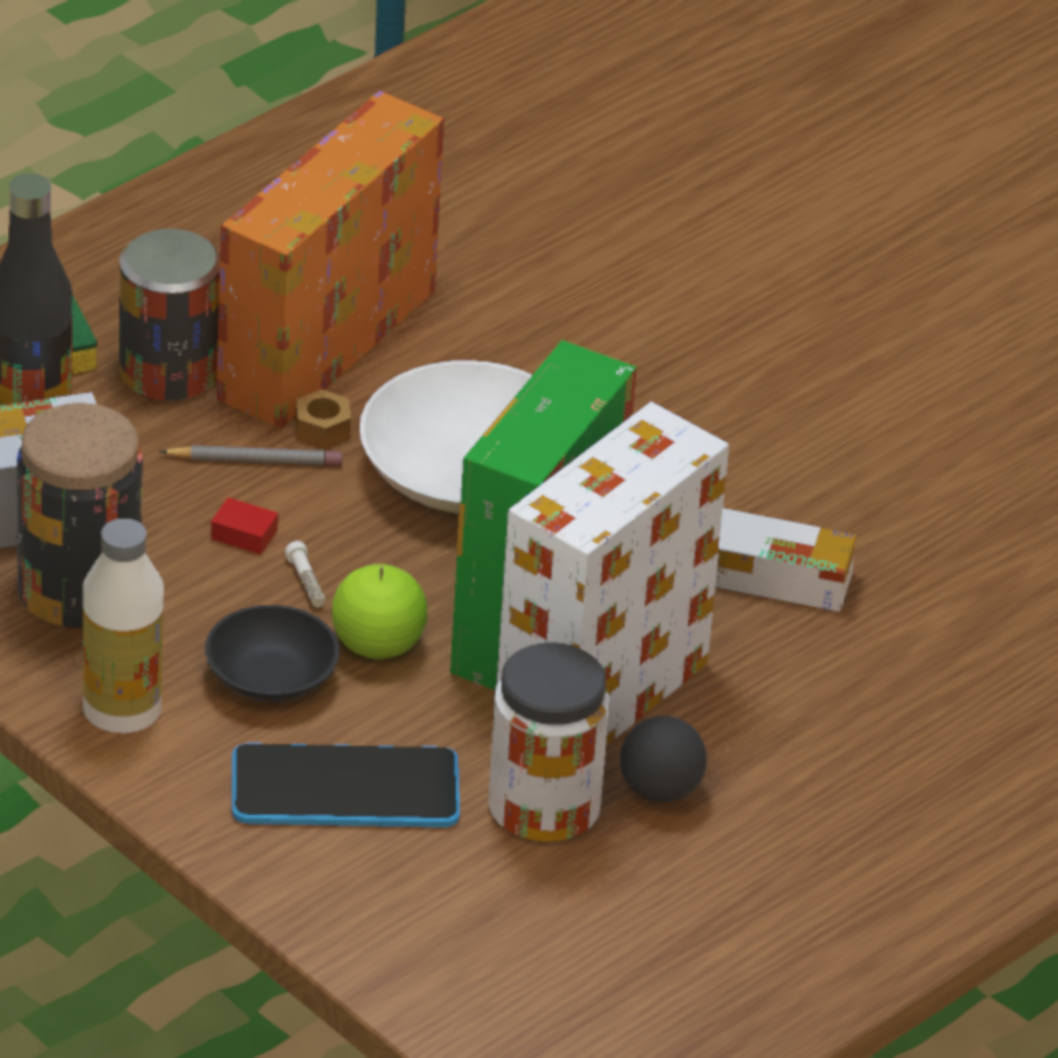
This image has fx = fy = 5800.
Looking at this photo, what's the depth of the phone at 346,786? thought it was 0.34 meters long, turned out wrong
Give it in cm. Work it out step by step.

Actual size ≈ 15.4 cm
Edge pixels: (232, 783), (458, 787)
Apparent size = √((458 - 232)² + (787 - 783)²) = 226 px
Distance = focal length · actual size / apparent size = 5800 · 15.4 / 226 = 395.2 cm
